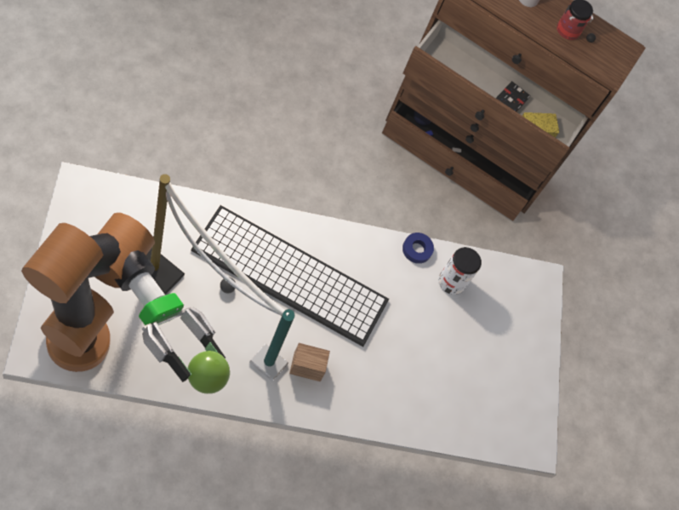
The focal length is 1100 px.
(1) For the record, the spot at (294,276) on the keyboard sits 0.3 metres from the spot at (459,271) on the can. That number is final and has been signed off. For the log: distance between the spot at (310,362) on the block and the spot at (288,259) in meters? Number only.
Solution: 0.2
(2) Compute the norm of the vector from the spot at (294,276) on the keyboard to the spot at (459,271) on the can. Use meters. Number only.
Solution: 0.3
